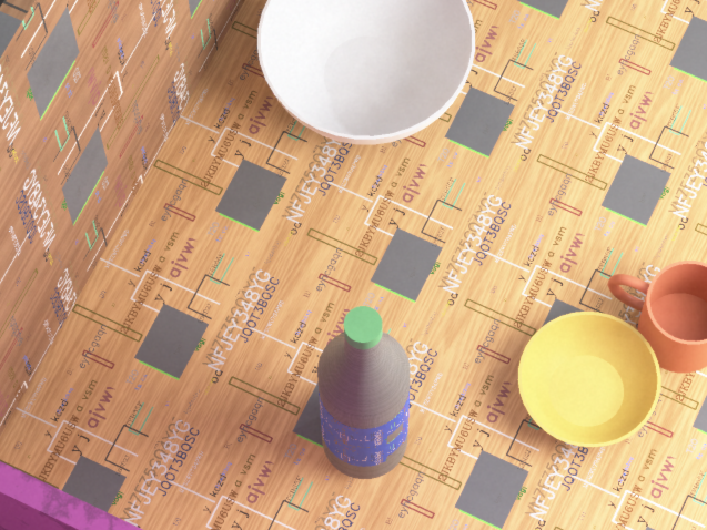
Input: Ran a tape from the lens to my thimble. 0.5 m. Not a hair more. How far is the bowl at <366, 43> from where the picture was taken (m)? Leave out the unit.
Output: 2.31
